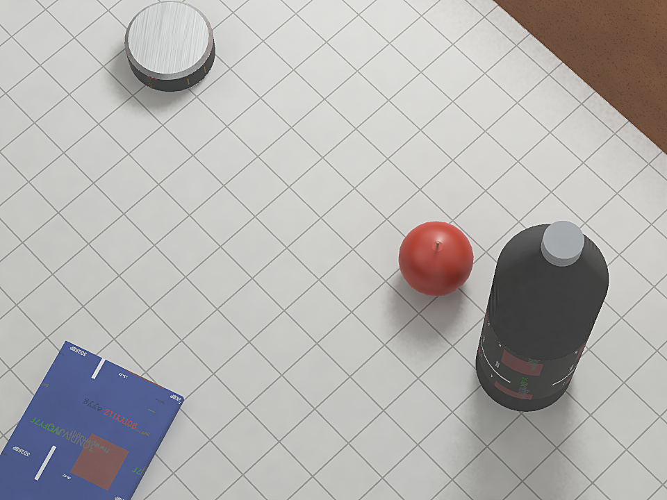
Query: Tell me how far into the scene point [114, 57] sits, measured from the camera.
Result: 1.64 m
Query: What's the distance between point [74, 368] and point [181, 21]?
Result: 0.35 m
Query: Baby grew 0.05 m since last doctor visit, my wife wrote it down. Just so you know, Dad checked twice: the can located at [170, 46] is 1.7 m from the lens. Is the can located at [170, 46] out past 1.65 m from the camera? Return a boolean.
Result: True
